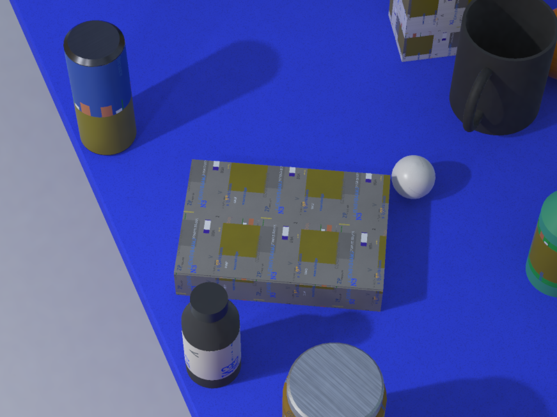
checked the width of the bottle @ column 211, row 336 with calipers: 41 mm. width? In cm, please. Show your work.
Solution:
True span: about 4.1 cm (given)
Answer: 4.1 cm
